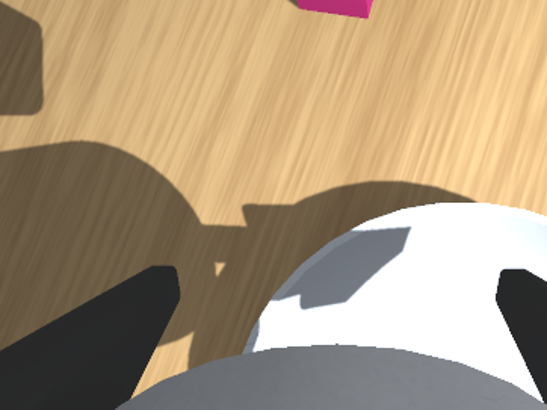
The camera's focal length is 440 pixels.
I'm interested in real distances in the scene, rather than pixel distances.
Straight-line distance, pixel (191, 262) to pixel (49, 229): 3.1 inches.
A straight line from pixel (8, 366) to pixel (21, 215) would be 7.3 inches long.
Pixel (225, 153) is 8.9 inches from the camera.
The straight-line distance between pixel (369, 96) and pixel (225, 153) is 3 inches.
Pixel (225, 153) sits 8.9 inches from the camera.
